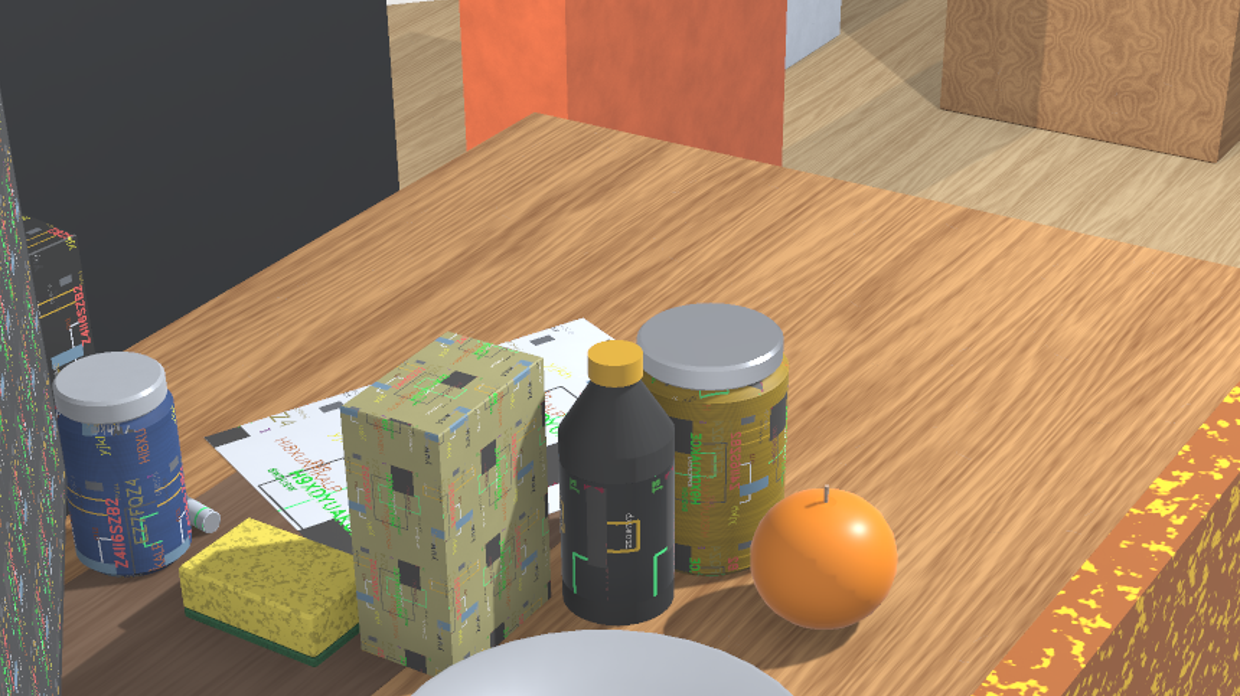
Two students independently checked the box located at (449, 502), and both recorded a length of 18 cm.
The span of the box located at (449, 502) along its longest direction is 18 cm.
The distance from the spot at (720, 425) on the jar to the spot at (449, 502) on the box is 17 cm.
